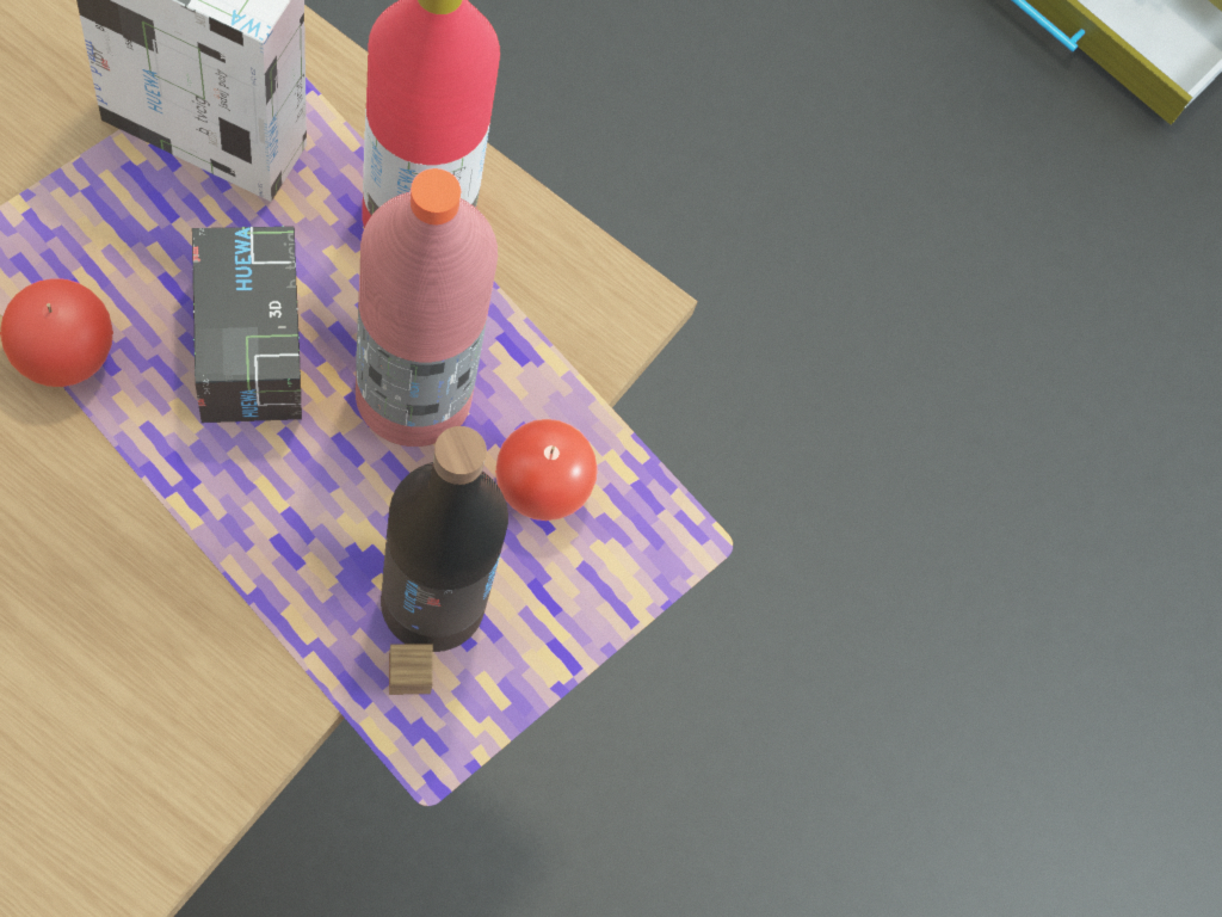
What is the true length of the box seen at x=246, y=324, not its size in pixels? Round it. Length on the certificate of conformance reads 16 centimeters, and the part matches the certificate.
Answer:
16 centimeters
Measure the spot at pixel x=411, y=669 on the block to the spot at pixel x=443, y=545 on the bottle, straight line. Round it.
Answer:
21 centimeters
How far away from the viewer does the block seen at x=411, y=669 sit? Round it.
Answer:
149 centimeters
